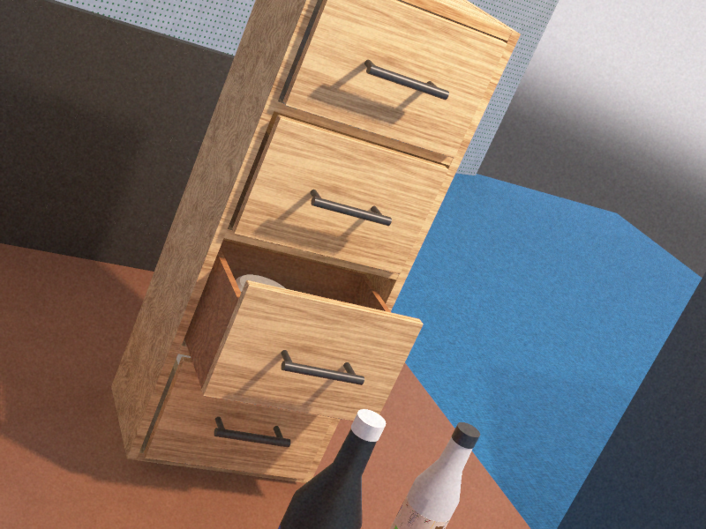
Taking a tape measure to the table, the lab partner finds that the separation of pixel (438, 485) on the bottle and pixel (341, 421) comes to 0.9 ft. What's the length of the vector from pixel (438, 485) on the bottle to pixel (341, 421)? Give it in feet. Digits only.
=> 0.9
